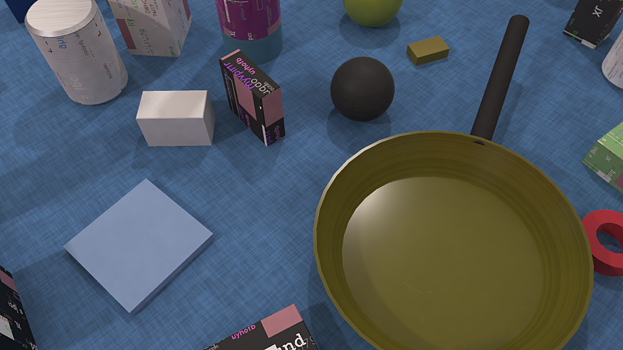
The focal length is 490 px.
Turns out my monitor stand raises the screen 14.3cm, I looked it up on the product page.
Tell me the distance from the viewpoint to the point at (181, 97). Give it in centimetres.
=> About 52.9cm
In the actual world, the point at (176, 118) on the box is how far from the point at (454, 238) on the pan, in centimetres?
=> About 30.5cm
